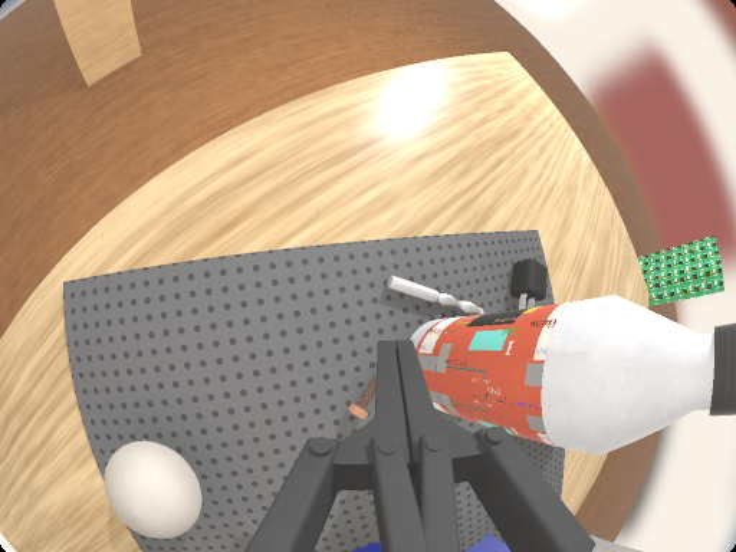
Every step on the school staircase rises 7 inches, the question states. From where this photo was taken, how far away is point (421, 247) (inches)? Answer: 8.1
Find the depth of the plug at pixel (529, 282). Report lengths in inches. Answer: 8.3
